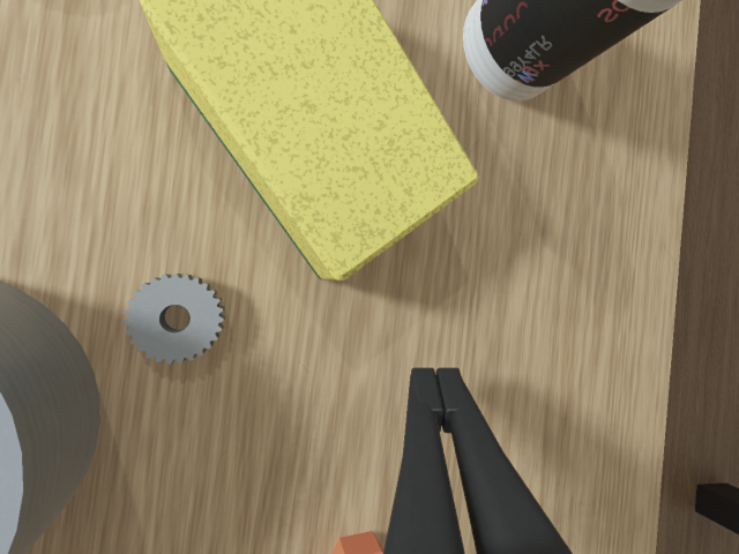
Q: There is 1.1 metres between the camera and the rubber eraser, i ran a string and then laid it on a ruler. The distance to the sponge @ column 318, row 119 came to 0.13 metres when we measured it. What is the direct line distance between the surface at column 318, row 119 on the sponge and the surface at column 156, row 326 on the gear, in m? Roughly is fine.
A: 0.1 metres
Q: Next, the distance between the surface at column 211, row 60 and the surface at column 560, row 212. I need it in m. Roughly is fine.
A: 0.18 metres
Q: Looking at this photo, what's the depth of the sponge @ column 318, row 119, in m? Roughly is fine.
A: 0.13 metres
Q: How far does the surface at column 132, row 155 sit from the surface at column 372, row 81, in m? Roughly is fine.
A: 0.1 metres
